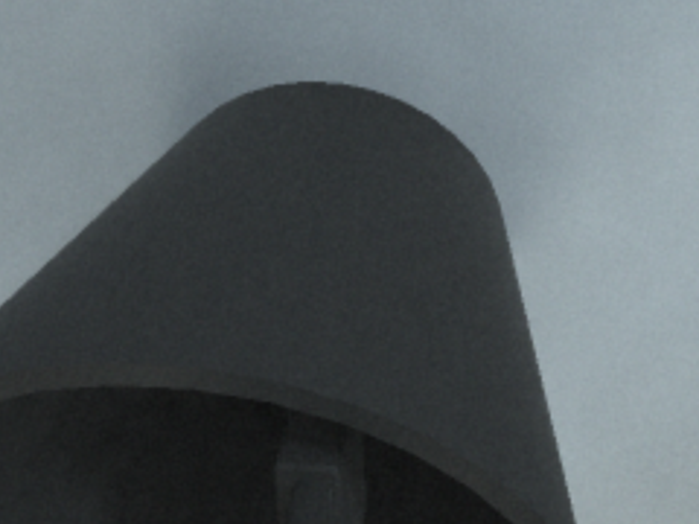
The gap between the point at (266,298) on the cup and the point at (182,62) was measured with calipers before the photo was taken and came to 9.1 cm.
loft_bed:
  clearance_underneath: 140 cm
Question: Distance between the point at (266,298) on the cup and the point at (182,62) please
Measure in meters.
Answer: From the point at (266,298) on the cup to the point at (182,62) it is 0.091 m.

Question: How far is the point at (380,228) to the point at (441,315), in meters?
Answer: Taking depth into account, the point at (380,228) and the point at (441,315) are 0.019 m apart.

